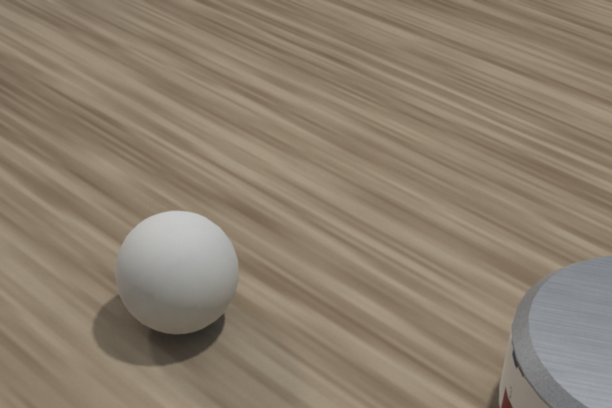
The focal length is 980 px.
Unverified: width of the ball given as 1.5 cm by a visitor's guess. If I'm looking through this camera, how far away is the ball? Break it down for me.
True span ≈ 3.9 cm
Endpoints: (133, 316), (220, 228)
Apparent span = √((220 - 133)² + (316 - 228)²) = 124 px
Depth = focal length · true span / apparent span = 980 · 3.9 / 124 = 30.8 cm
